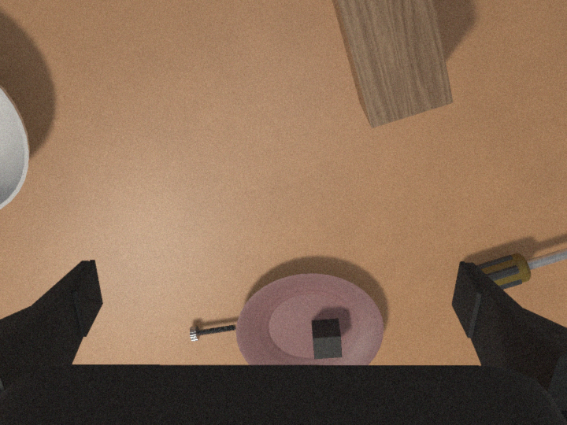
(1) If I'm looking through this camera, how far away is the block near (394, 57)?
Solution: Around 0.33 meters.
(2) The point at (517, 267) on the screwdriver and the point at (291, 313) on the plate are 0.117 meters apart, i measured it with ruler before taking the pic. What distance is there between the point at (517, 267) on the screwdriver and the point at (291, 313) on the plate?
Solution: 0.117 meters.
